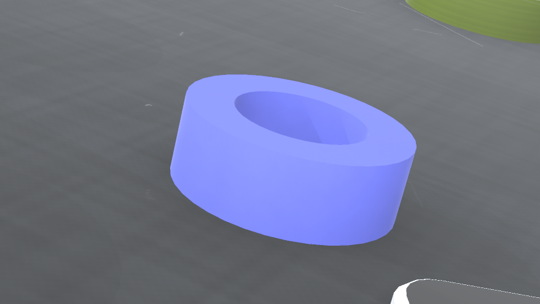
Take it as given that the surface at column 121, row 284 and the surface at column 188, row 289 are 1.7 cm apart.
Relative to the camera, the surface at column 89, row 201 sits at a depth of 30.8 cm.
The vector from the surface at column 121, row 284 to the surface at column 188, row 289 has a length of 1.7 cm.
